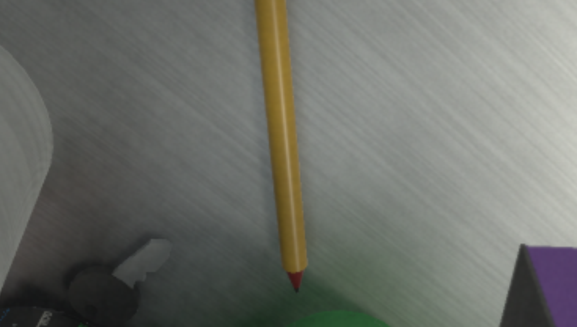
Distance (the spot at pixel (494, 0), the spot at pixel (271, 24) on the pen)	5 cm
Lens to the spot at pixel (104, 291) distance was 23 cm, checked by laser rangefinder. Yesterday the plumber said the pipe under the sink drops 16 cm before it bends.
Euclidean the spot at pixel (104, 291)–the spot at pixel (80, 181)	4 cm
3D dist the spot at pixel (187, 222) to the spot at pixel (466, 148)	8 cm
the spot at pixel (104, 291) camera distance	23 cm
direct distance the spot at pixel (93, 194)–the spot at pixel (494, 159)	10 cm
